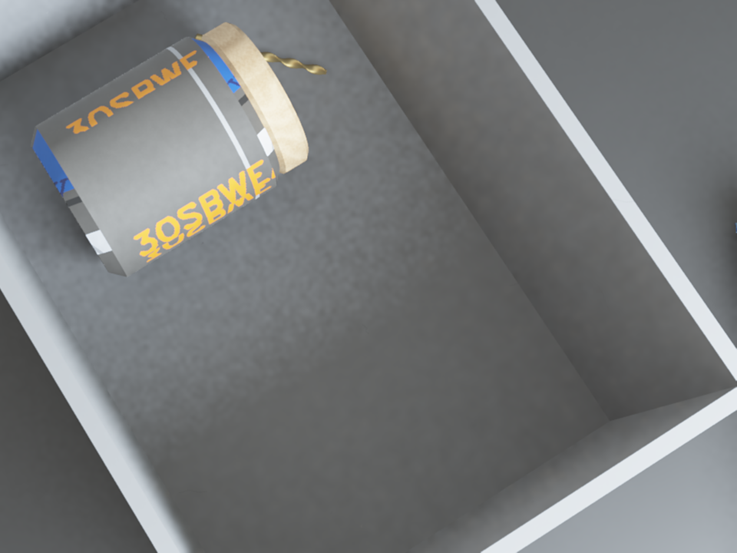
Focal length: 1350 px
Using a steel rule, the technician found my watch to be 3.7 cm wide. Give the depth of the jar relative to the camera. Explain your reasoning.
Actual size ≈ 10.3 cm
Opposite edges: (69, 208), (279, 81)
Size in pixels = sqrt((279 - 69)^2 + (208 - 81)^2) = 245 px
Distance from the camera = focal length * actual size / size in pixels = 1350 * 10.3 / 245 = 56.8 cm
